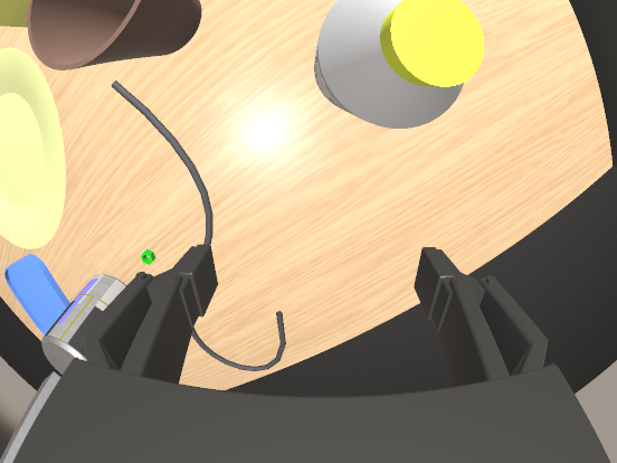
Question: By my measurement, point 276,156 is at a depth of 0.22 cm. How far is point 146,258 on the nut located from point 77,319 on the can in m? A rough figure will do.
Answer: approx 0.09 m

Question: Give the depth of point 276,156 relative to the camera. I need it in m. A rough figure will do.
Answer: 0.22 cm can't be right. It looks like about 0.22 m.

